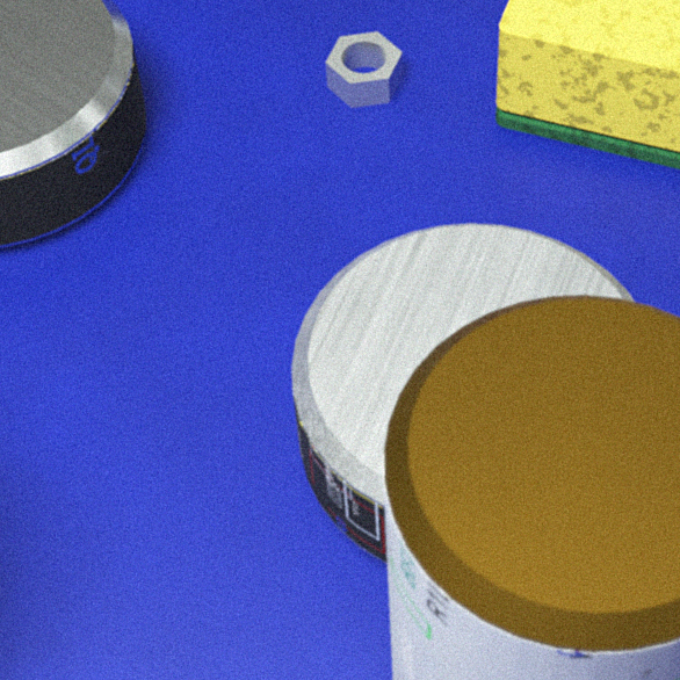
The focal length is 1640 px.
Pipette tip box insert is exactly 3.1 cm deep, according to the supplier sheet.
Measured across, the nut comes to 2.2 cm.
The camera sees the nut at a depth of 47.9 cm.
